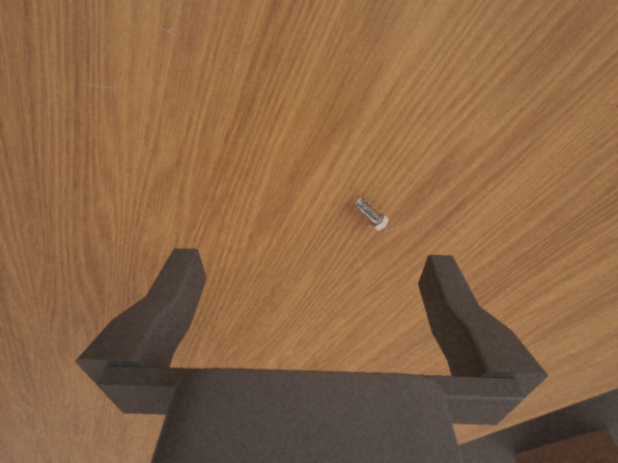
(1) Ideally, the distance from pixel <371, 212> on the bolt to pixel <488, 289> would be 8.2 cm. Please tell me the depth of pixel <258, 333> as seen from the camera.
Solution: 24.8 cm or so.
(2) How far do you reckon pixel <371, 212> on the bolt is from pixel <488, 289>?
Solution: Roughly 10.2 cm.
